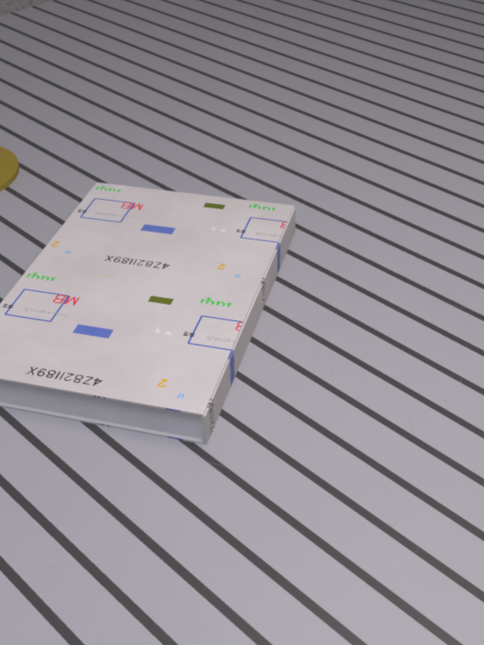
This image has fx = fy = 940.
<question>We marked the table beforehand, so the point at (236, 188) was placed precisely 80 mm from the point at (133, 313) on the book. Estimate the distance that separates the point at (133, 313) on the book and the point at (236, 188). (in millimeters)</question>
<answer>80 mm.</answer>
